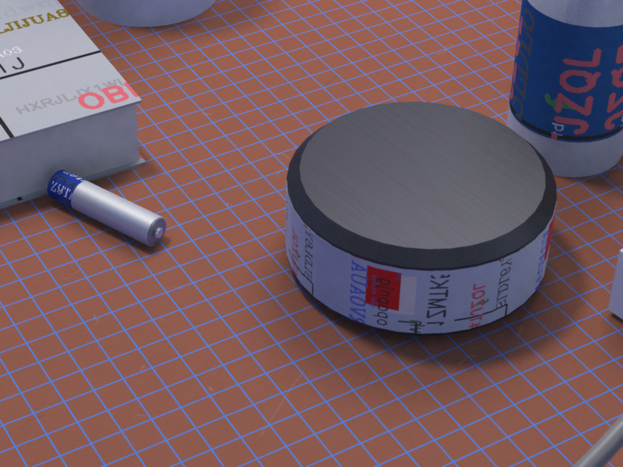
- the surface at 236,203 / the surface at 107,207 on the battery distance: 1.8 in.
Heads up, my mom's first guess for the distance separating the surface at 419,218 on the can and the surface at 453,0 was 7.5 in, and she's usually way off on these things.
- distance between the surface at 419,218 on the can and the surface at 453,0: 7.7 in.
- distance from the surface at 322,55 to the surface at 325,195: 5.5 in.
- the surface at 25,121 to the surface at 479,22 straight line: 8 in.
